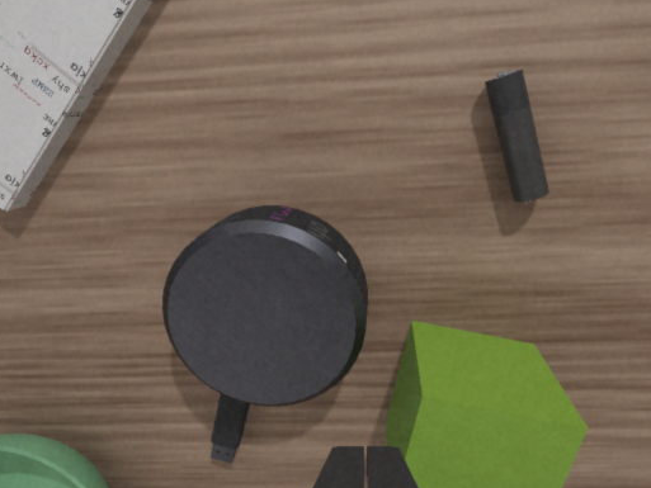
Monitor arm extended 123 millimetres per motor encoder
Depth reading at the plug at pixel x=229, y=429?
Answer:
approximately 234 millimetres
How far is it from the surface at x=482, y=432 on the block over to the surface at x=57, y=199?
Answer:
approximately 209 millimetres
